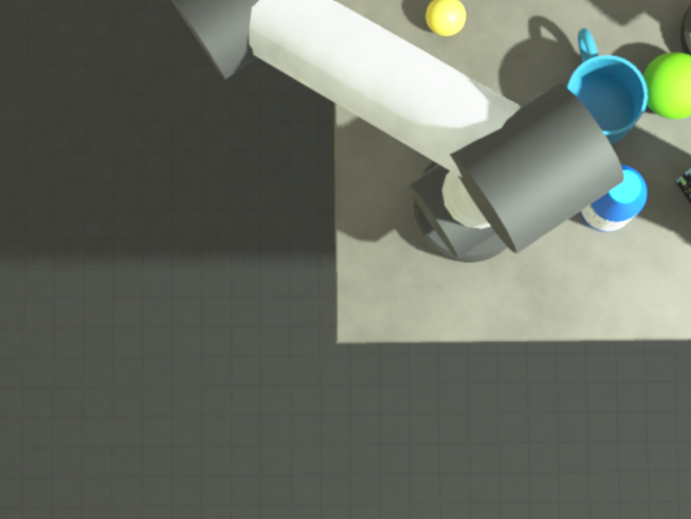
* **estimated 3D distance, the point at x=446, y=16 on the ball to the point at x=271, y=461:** 1.1 metres
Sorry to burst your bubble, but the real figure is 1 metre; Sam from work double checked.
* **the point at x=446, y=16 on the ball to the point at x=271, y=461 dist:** 1 metre
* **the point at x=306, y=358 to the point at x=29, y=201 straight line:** 0.4 metres
